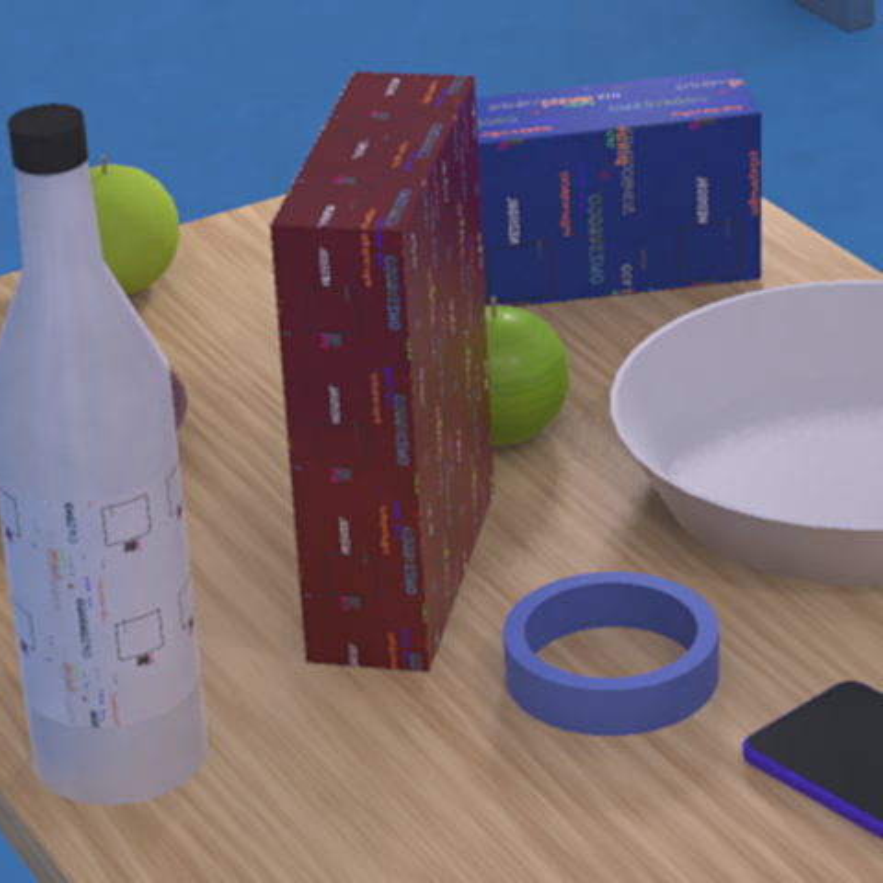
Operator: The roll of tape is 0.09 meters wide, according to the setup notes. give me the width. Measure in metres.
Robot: 0.09 meters
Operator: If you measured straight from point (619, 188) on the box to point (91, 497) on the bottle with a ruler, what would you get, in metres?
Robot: roughly 0.5 meters
